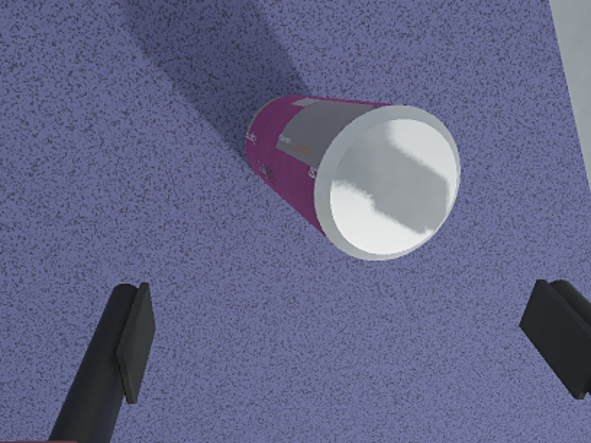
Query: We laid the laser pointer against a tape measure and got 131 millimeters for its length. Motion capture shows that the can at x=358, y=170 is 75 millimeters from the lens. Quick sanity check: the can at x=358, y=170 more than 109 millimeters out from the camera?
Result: no
